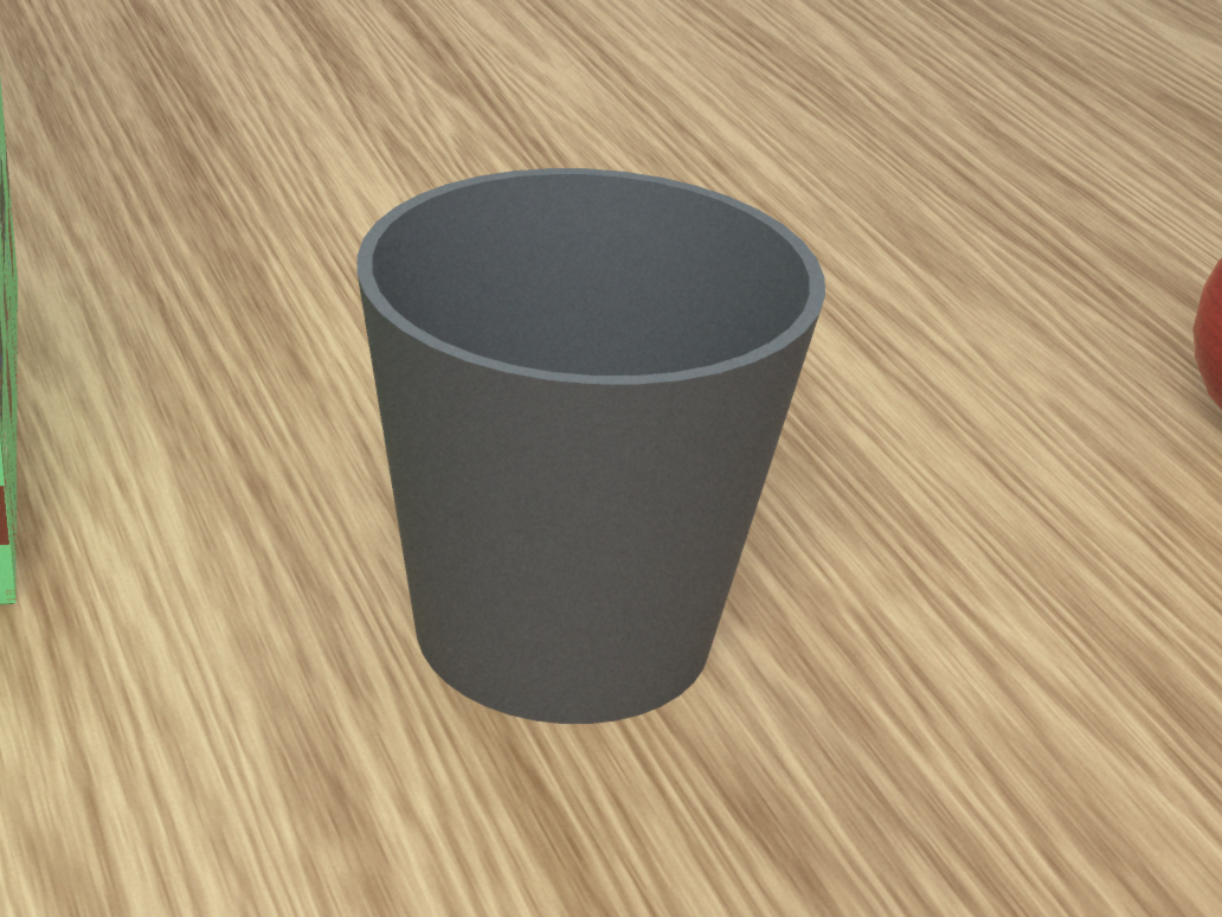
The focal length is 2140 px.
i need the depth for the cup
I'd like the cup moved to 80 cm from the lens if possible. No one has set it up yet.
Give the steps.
Physical span ≈ 7.9 cm
Endpoints: (374, 375), (758, 500)
Span in the image = sqrt((758 - 374)^2 + (500 - 375)^2) = 404 px
Distance from the camera = focal length * physical span / span in the image = 2140 * 7.9 / 404 = 41.8 cm
